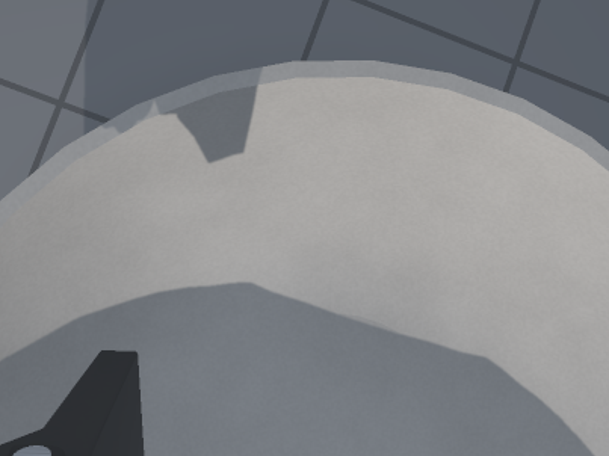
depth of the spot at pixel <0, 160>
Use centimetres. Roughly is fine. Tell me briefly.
That's 19 centimeters.

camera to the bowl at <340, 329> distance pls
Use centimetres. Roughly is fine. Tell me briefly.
Close to 19 centimeters.

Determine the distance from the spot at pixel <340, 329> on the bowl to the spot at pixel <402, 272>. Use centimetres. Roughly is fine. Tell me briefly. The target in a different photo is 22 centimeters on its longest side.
About 2 centimeters, straight-line.

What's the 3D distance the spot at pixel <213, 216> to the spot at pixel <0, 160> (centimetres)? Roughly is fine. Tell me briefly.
It comes to 5 centimeters.

